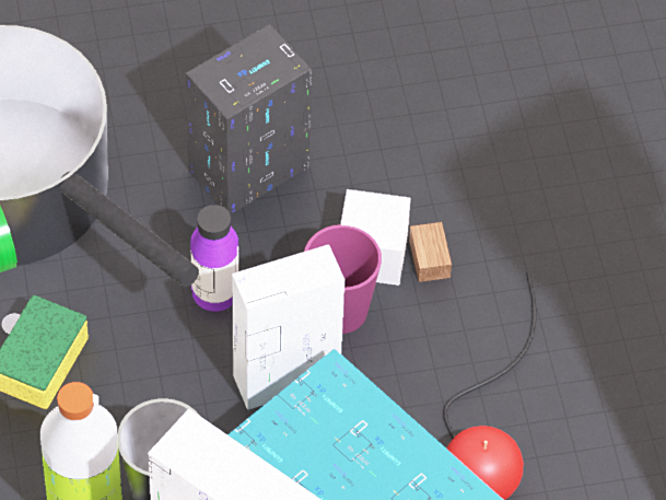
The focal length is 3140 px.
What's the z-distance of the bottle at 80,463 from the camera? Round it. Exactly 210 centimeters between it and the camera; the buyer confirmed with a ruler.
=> 210 centimeters
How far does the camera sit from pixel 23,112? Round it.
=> 239 centimeters
